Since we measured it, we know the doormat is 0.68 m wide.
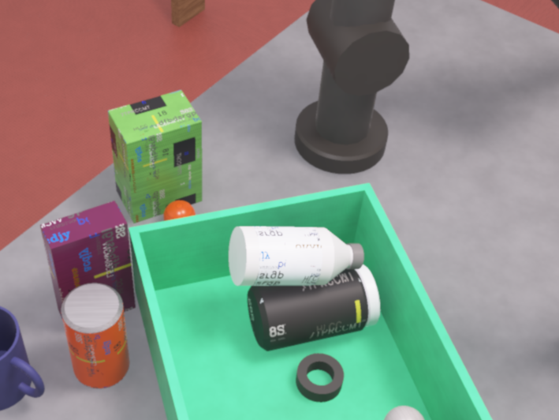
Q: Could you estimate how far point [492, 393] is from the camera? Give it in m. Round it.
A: 1.02 m
